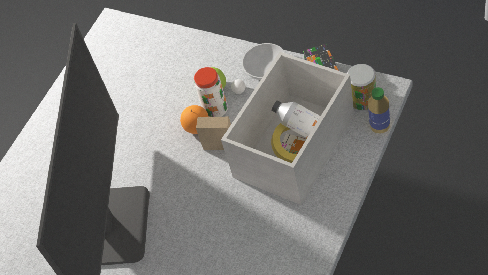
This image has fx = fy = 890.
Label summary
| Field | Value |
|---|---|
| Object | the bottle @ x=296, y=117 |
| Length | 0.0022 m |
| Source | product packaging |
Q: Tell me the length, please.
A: I think there's been a mix-up: it looks like 0.12 m, not 0.0022 m.
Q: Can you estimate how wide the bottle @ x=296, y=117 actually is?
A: 0.06 m
